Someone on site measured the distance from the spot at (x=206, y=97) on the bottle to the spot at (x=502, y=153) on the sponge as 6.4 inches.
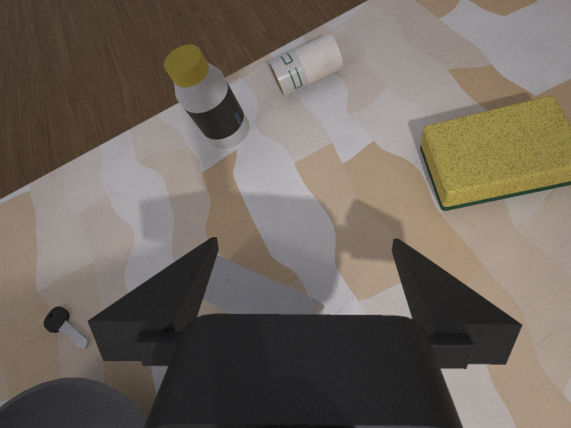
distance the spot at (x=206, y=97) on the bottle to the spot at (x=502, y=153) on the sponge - 6.4 inches
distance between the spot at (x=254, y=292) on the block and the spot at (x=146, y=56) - 55.1 inches
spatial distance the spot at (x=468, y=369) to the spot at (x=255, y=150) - 6.9 inches
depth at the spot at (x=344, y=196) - 8.2 inches
